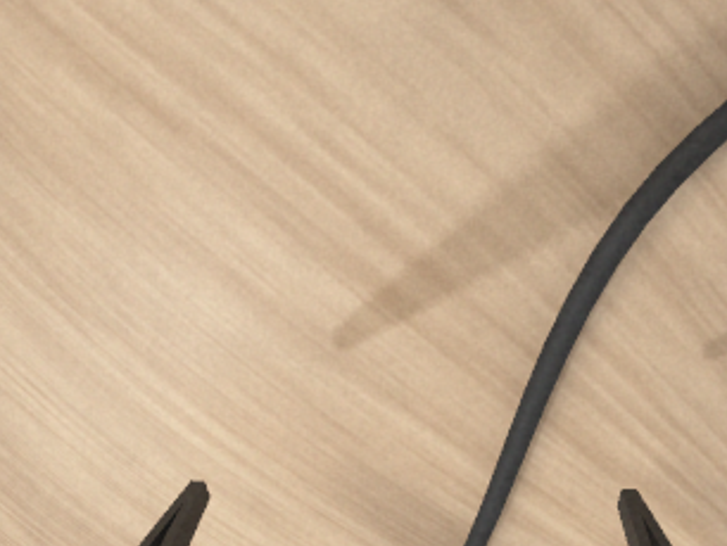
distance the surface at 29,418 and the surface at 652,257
That's roughly 193 millimetres.
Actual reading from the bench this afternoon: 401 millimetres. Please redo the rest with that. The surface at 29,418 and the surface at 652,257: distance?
401 millimetres
